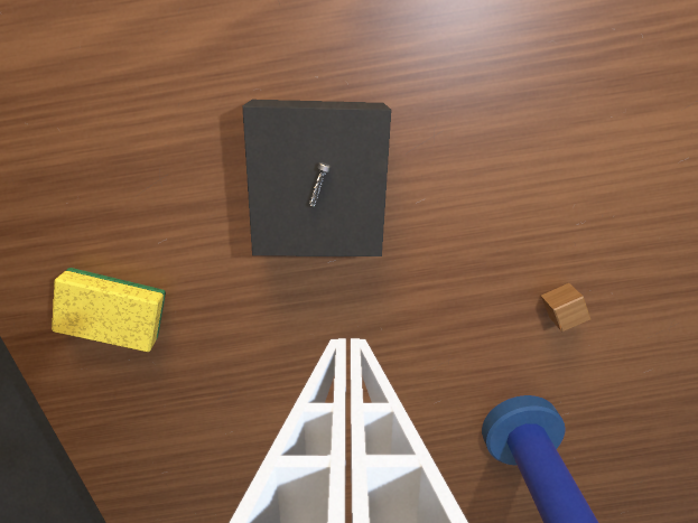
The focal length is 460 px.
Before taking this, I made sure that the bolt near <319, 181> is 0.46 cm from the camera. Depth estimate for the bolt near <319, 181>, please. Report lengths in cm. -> That 0.46 cm doesn't fit this picture. I'd estimate 34.1 cm.
